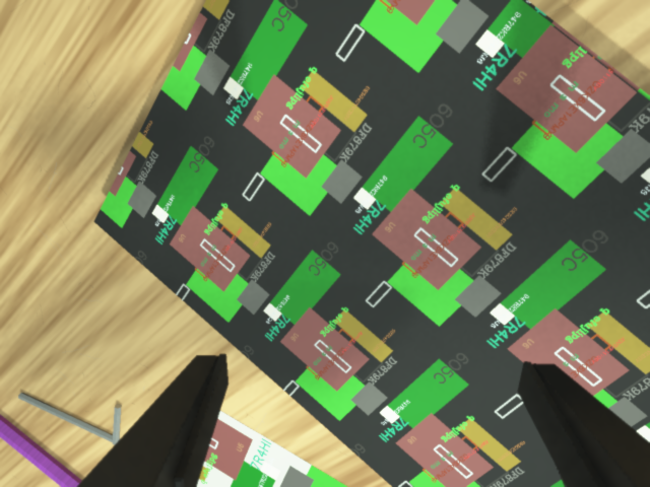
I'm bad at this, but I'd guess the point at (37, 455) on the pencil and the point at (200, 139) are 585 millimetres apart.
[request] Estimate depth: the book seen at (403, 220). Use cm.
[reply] 17
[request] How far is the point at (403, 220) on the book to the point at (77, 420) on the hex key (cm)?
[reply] 22.8
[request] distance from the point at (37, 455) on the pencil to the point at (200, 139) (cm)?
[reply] 23.4
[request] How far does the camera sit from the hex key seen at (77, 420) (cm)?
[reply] 27.7
